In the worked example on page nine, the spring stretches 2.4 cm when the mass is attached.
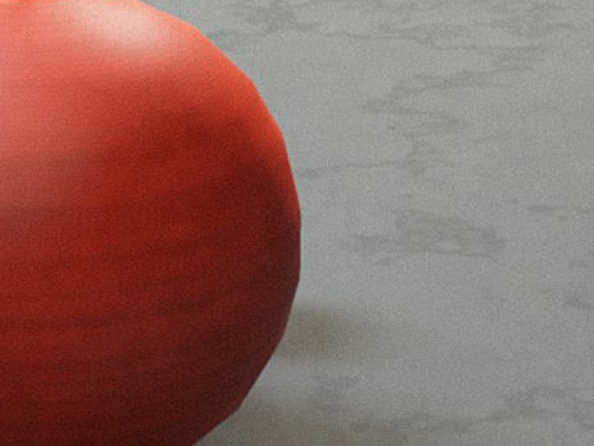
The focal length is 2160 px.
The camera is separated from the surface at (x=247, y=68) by 52.5 cm.
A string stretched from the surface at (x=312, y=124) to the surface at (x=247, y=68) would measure 5 cm.
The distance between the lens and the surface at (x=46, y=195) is 26.7 cm.
